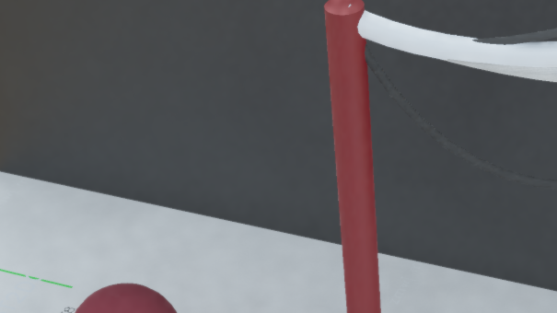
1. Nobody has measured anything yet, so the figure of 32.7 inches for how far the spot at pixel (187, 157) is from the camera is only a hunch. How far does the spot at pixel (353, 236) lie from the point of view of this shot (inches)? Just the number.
28.7
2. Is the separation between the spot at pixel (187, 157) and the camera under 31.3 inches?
nope
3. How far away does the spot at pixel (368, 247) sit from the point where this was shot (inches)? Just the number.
28.9
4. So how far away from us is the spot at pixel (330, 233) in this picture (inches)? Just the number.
37
